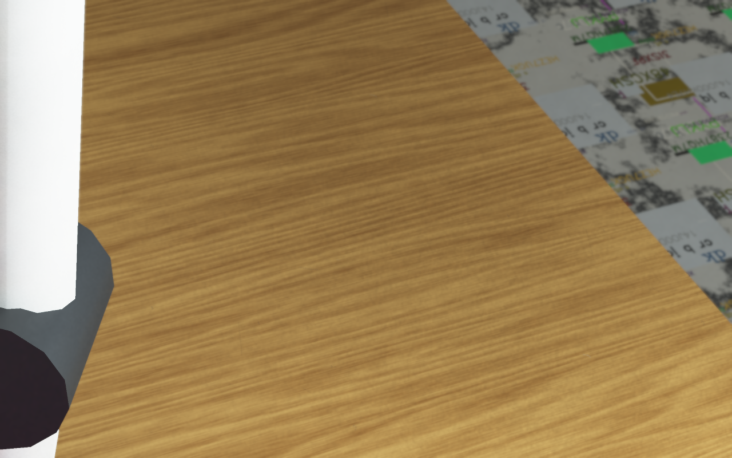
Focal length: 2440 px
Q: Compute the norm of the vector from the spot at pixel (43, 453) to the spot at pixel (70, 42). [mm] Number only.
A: 199
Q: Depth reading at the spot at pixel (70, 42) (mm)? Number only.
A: 823
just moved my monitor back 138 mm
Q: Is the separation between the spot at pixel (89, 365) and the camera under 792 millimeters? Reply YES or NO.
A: NO
